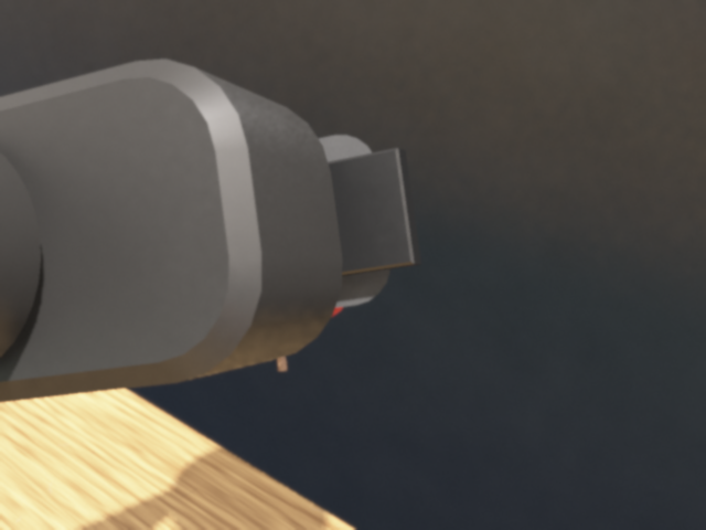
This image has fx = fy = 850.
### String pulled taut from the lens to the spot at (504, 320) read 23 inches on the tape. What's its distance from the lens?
23 inches.

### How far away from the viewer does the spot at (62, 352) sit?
5.3 inches.

